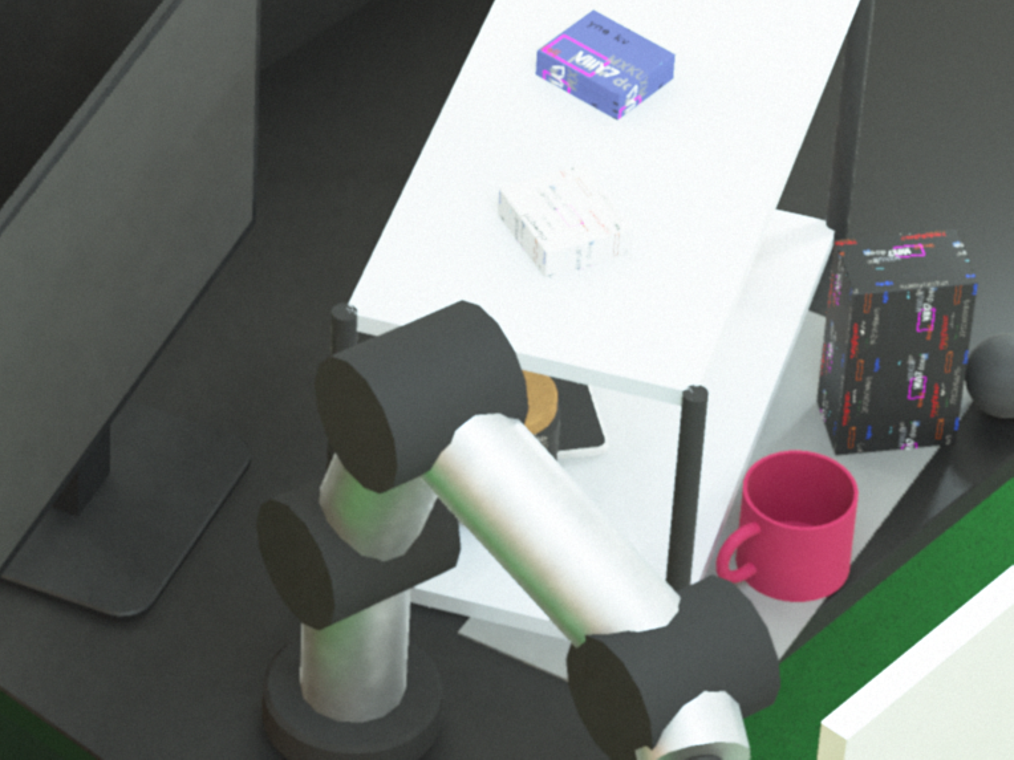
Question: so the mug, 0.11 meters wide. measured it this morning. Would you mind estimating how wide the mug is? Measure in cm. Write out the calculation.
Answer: True span = 11.0 cm (your figure)
Answer: 11.0 cm
